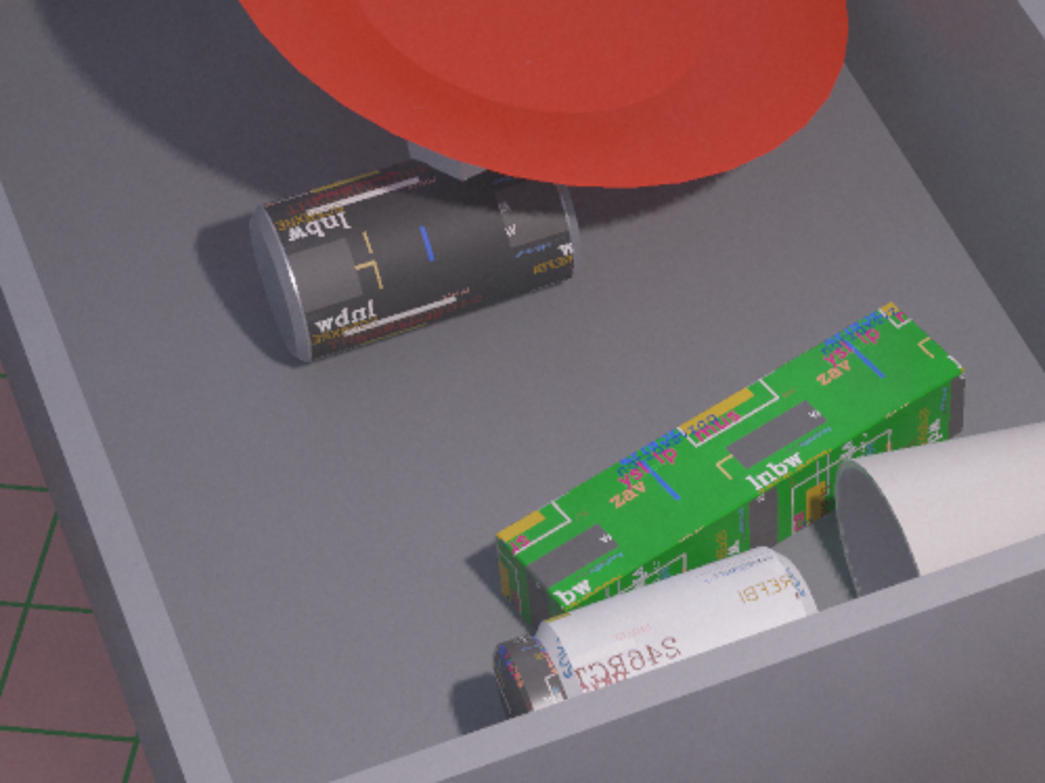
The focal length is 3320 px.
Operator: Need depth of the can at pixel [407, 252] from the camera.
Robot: ~1.32 meters
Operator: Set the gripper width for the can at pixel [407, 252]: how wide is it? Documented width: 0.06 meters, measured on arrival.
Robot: 0.06 meters
